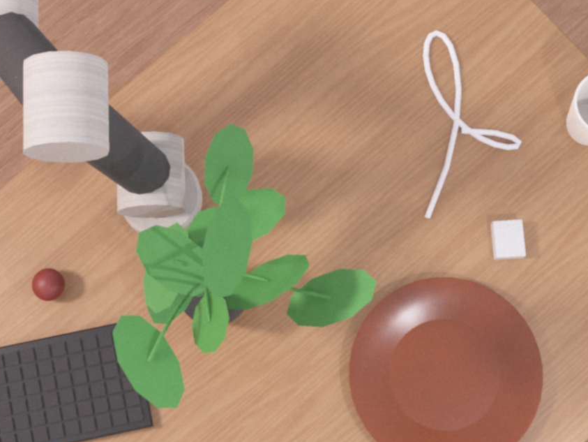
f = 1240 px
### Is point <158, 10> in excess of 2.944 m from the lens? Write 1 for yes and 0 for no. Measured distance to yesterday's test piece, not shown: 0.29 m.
0

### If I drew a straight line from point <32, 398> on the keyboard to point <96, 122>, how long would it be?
Point <32, 398> on the keyboard and point <96, 122> are 0.502 m apart.

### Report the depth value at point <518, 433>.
The z-distance from the camera to point <518, 433> is 1.481 m.

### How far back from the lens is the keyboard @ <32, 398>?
Along the camera's viewing axis, the keyboard @ <32, 398> is 1.481 m out.

